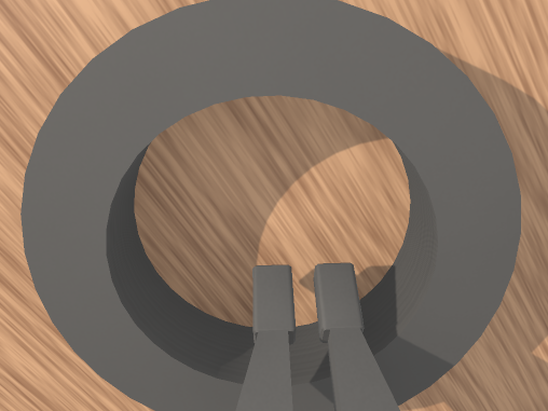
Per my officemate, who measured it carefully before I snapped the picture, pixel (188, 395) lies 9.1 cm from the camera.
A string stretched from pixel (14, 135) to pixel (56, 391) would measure 6.3 cm.
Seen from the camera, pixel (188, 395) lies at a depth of 9.1 cm.
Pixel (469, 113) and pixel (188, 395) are 7.1 cm apart.
